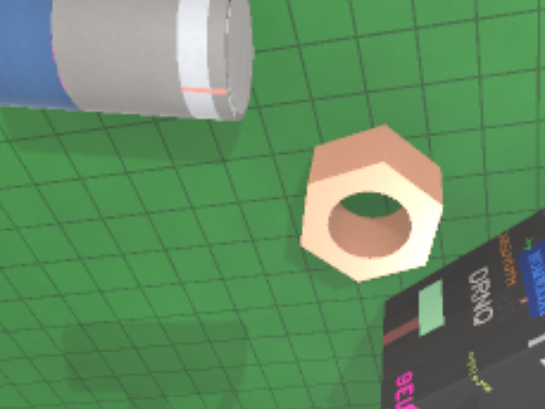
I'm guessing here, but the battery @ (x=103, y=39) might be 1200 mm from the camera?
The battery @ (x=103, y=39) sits 157 mm from the camera.
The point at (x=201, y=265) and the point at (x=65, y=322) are 66 mm apart.
